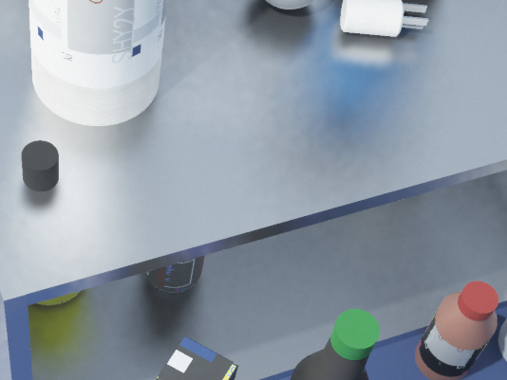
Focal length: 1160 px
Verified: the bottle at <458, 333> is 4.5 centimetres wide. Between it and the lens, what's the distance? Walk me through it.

True span = 4.5 cm (as stated)
Endpoints: (434, 315), (484, 348)
Span in pixels = √((484 − 434)² + (348 − 315)²) = 60 px
Depth = focal length × true span ÷ span in pixels = 1160 × 4.5 ÷ 60 = 87.0 cm
